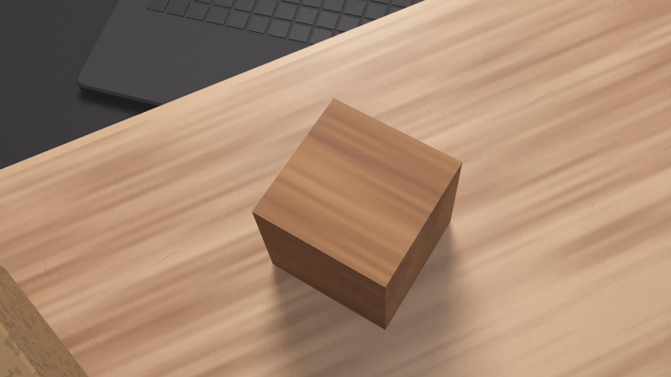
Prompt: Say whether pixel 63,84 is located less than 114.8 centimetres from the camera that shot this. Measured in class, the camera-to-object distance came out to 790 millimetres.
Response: Yes.

